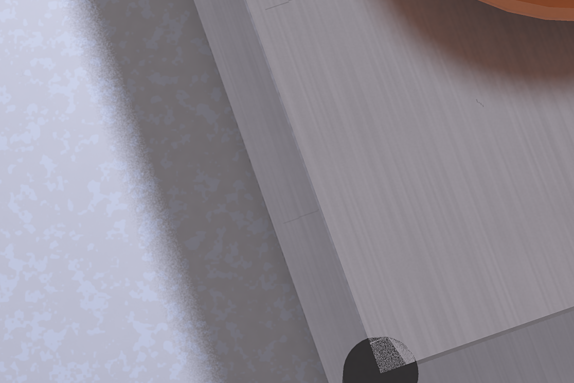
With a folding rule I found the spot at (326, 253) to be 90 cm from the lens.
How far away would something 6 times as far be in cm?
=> 540
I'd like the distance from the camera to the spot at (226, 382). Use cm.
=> 89.5
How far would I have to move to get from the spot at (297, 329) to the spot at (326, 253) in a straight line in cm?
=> 4
